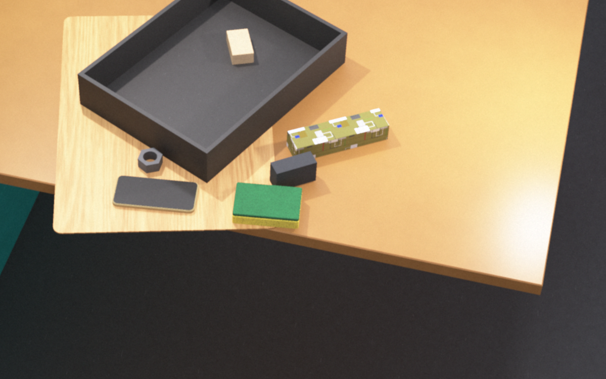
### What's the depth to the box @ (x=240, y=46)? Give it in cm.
The camera is 284 cm from the box @ (x=240, y=46).

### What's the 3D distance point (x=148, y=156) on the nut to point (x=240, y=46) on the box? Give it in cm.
~31 cm

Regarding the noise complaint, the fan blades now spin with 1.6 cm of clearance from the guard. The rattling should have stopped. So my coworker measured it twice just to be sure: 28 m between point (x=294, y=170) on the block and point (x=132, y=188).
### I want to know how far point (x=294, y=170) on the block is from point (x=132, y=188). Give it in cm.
About 28 cm, going by the photo. Is 28 m a typo?

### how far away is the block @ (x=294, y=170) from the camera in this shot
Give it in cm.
262 cm or so.

